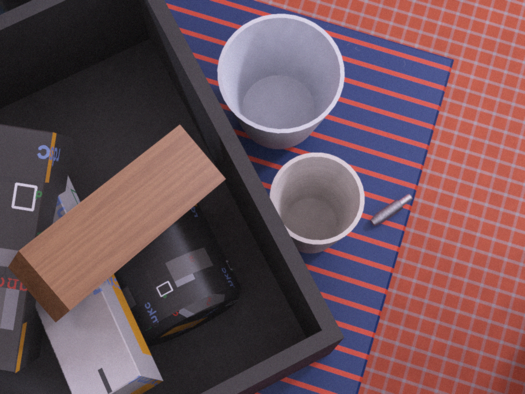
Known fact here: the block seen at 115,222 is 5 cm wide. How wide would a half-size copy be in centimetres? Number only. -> 2.5
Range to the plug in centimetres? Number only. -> 80.4
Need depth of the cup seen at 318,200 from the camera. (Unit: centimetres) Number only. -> 81.1
